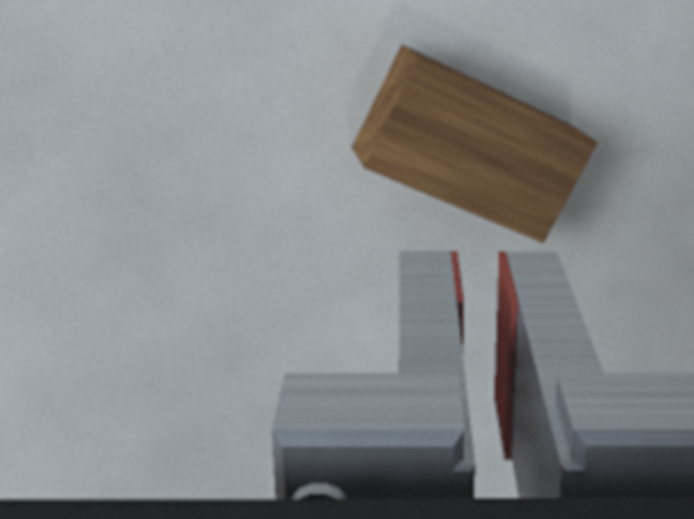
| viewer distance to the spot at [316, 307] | 0.223 m. |
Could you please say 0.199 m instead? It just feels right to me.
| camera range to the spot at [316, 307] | 0.223 m. |
